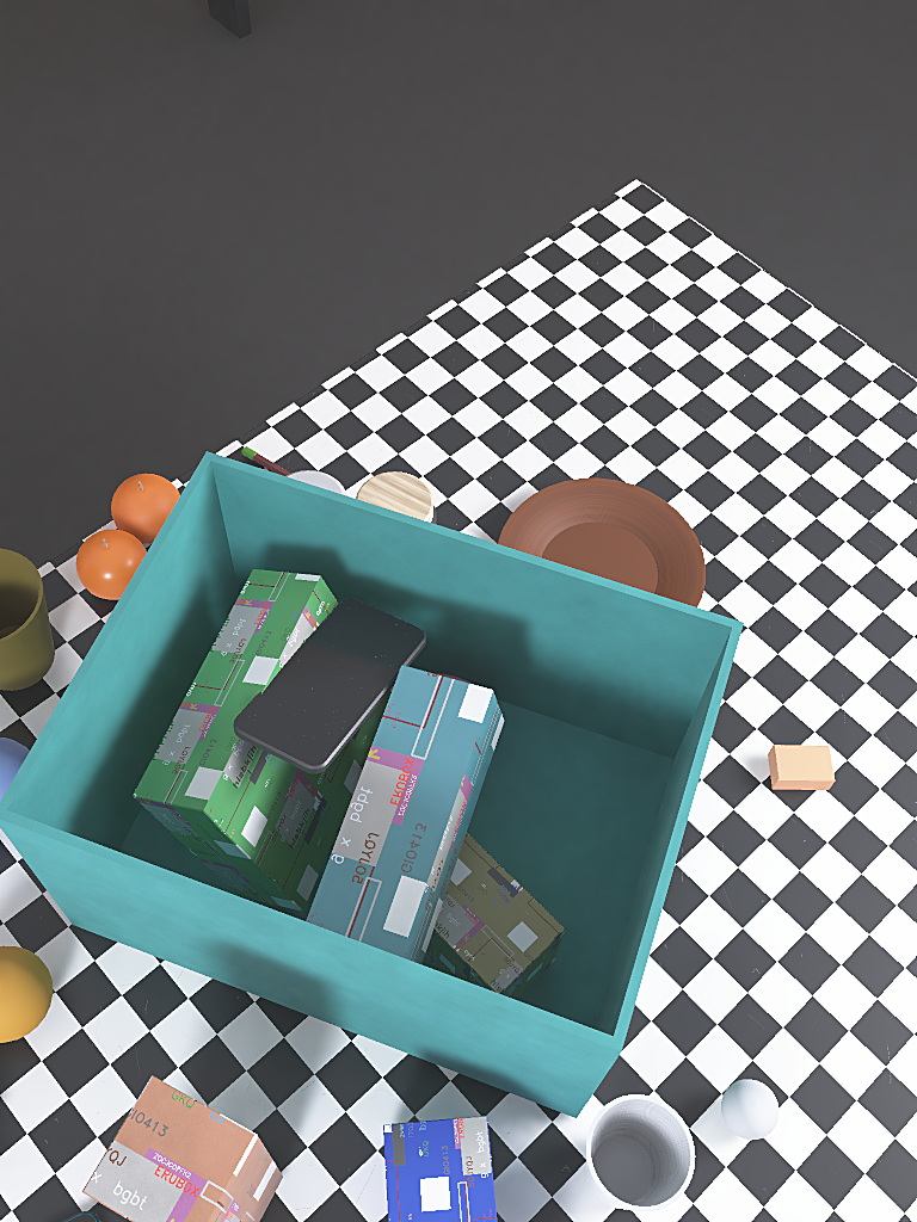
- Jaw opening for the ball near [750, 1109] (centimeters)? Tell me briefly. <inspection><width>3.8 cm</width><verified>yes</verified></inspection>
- 3.8 cm, as you mentioned.
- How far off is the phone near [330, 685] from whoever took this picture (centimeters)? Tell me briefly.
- It's 89.1 cm away.
